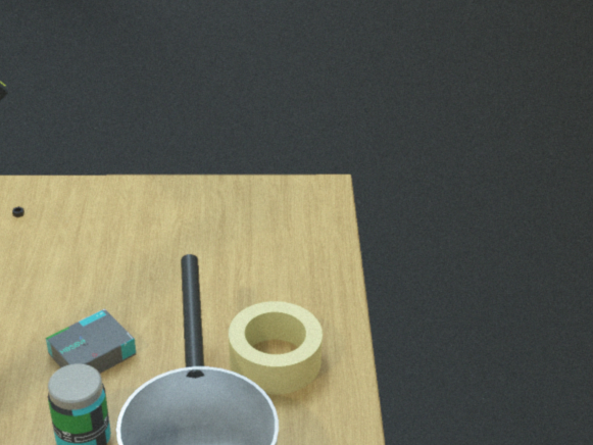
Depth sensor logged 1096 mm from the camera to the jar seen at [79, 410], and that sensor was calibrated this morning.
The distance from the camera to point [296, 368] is 1212 mm.
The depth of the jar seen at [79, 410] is 1096 mm.
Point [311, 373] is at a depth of 1239 mm.
